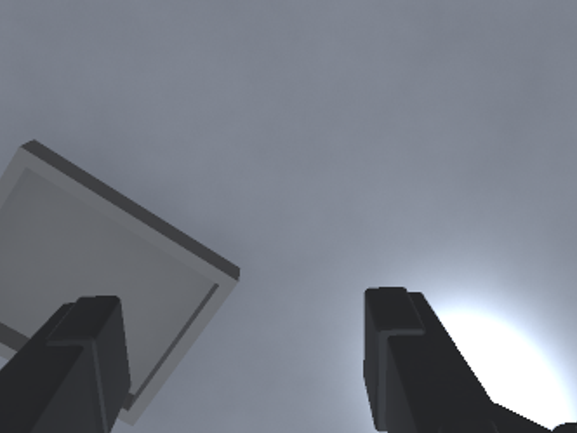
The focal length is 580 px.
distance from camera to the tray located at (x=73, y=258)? 0.27 m
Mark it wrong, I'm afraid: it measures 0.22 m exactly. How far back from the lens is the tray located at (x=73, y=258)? 0.22 m
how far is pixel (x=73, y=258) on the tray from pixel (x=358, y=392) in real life 0.13 m
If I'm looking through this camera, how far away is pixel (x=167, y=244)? 0.21 m
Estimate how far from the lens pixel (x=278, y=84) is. 0.21 m
